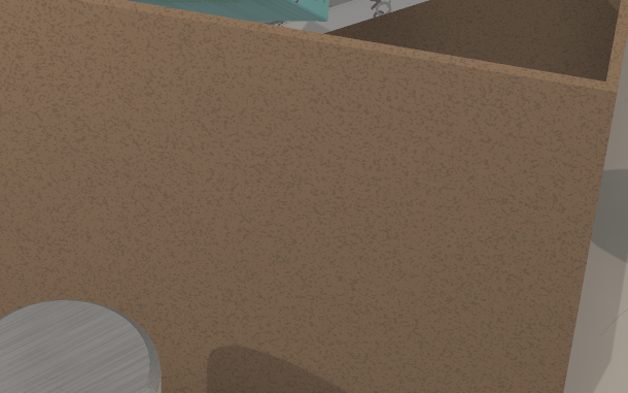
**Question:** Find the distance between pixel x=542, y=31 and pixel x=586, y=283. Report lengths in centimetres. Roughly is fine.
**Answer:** Approximately 17 centimeters

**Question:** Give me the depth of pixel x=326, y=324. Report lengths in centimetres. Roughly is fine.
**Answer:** Approximately 93 centimeters

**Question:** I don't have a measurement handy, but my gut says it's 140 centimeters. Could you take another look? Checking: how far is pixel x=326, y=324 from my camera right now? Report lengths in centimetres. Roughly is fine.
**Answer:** Approximately 93 centimeters

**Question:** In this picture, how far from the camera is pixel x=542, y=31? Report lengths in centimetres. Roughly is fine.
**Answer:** Approximately 116 centimeters

